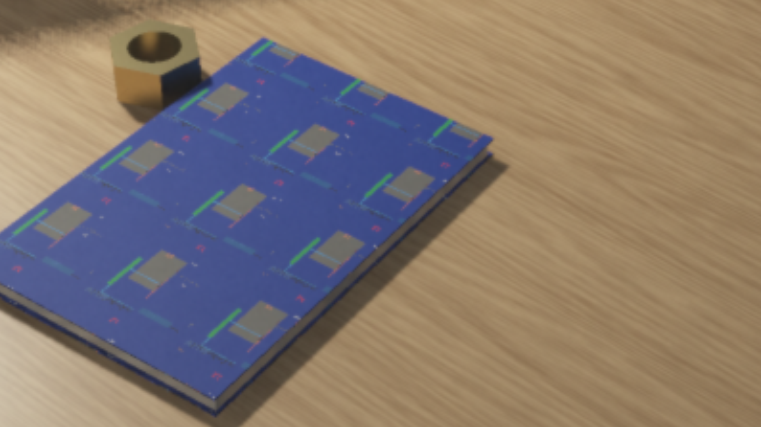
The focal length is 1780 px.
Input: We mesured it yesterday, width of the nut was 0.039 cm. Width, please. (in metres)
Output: That 0.039 cm doesn't fit this picture. I'd estimate 0.039 m.
